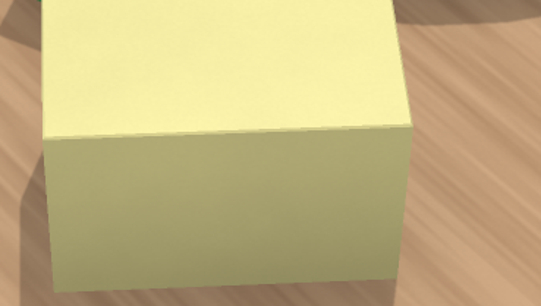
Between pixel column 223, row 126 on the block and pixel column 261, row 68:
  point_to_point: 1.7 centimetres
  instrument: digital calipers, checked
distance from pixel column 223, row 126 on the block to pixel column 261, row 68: 1.7 centimetres
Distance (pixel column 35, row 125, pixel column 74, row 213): 5.3 centimetres
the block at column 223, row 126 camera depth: 39.6 centimetres
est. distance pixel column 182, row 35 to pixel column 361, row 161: 4.2 centimetres
